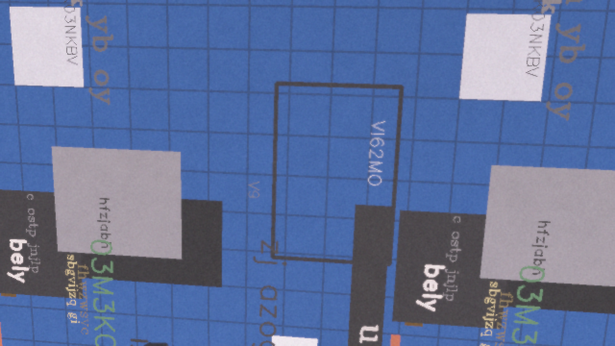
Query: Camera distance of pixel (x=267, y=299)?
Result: 0.157 m
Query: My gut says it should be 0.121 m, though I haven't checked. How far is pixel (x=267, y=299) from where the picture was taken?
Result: 0.157 m
